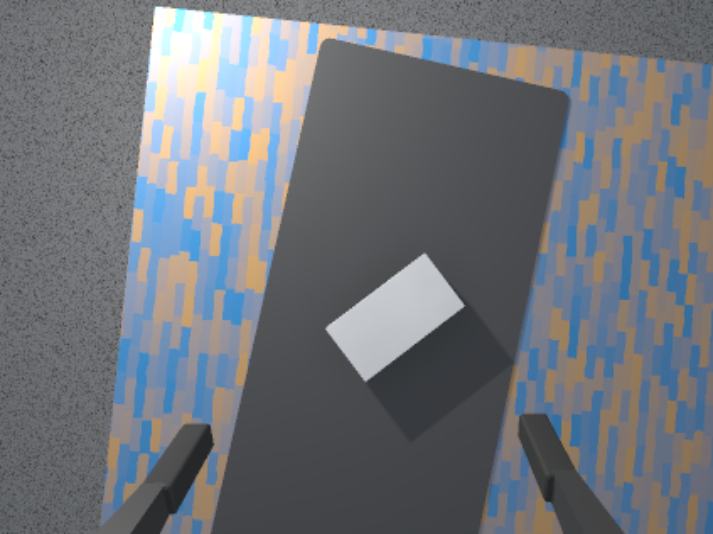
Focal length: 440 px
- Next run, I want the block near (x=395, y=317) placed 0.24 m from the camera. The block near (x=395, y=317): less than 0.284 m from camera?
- No
